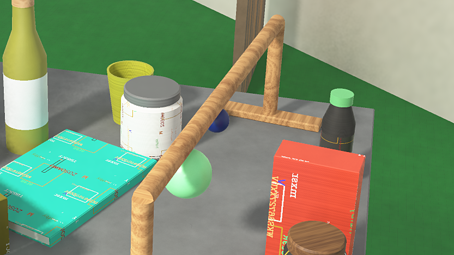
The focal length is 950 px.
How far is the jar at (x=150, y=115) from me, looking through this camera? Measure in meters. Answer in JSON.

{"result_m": 1.29}

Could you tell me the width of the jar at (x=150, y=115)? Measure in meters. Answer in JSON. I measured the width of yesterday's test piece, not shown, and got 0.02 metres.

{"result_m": 0.08}

